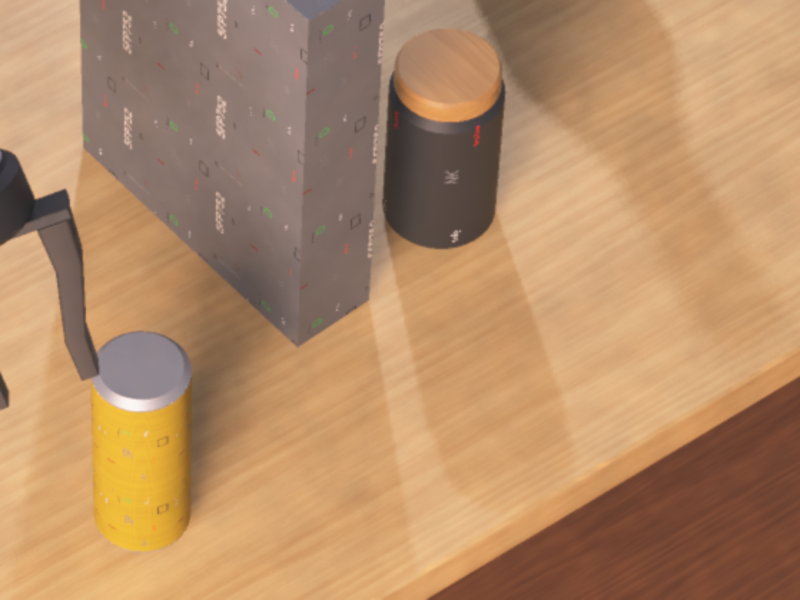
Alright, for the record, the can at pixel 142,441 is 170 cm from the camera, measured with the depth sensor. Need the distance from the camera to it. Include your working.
Depth = 170.0 cm (as stated)
There's nothing to calculate: the depth is 170.0 cm.
